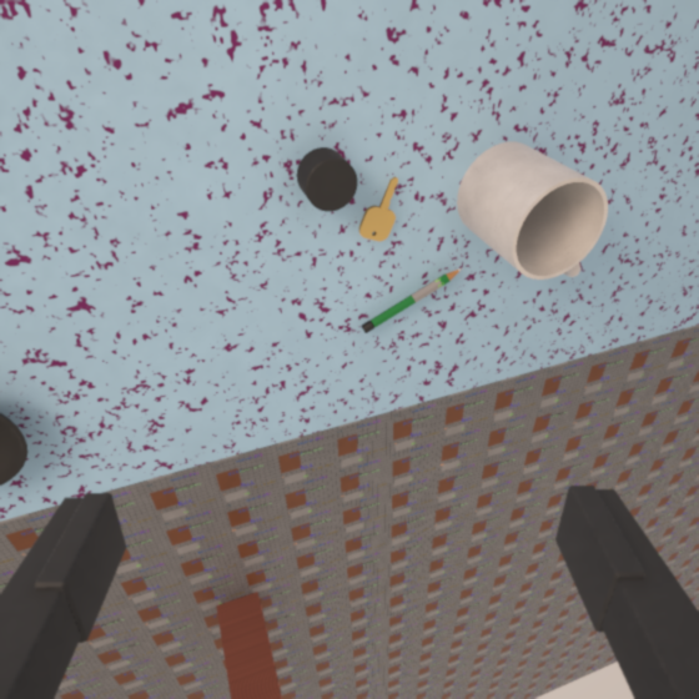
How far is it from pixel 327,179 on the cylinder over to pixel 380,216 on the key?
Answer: approx. 6.8 cm
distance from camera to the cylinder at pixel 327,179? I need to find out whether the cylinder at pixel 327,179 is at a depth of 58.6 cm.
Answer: approx. 36.1 cm
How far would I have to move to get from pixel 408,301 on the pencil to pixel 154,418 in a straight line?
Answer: approx. 24 cm
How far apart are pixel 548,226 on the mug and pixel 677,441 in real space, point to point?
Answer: approx. 237.8 cm
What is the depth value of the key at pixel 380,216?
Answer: approx. 41.7 cm
